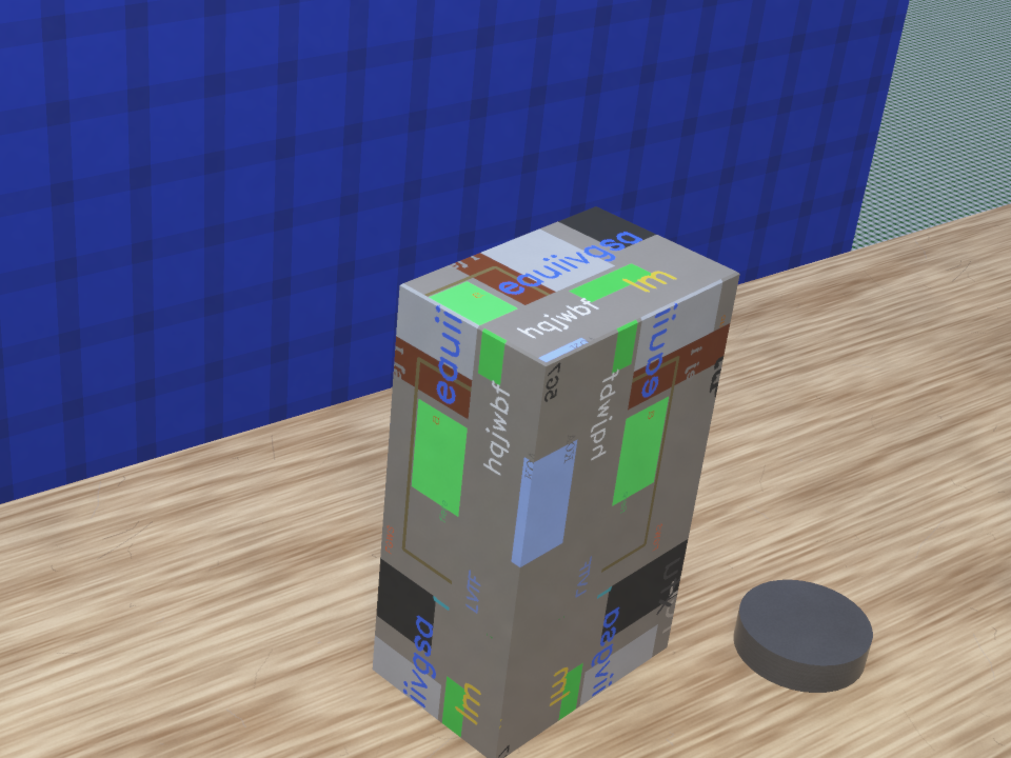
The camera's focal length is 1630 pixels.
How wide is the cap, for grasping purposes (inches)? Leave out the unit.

1.9

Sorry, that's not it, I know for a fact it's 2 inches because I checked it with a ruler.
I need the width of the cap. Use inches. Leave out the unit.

2

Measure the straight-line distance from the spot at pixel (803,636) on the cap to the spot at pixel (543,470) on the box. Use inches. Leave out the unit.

6.9

